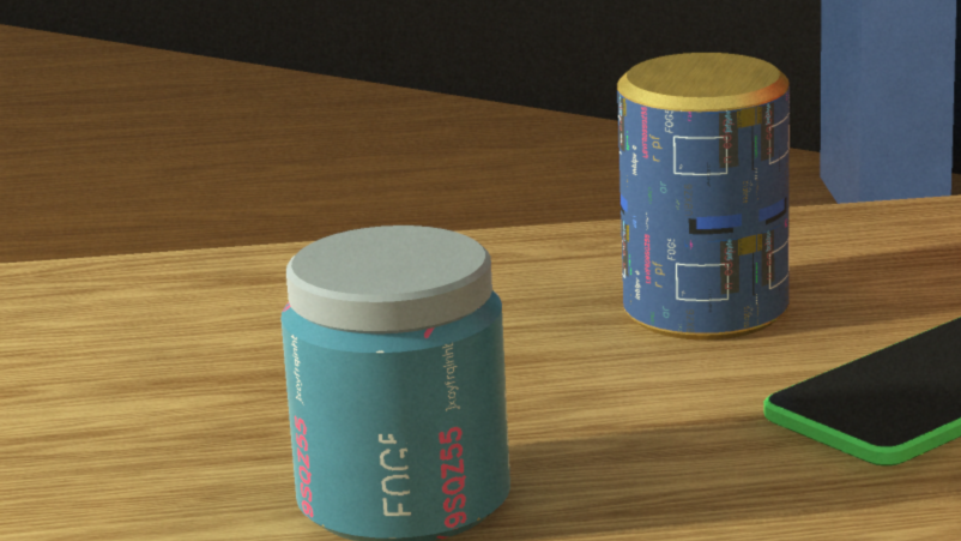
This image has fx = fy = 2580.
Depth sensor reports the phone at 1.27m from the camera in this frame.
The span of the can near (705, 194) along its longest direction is 0.15m.
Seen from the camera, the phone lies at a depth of 1.27m.
